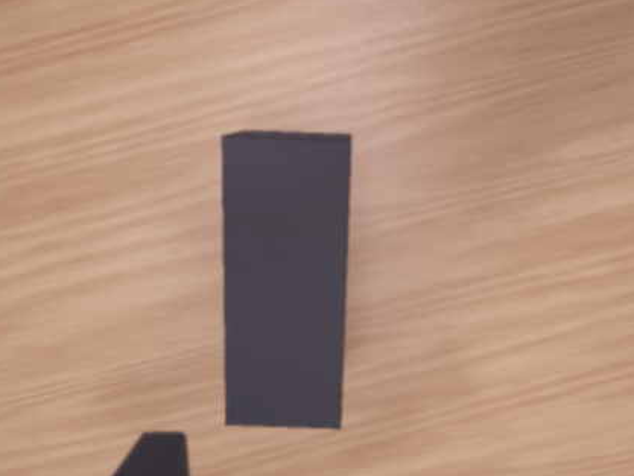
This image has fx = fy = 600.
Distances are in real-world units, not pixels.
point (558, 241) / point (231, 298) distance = 13.6cm
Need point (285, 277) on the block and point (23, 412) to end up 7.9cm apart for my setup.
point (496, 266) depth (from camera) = 24.7cm
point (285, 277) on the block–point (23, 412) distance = 15.2cm
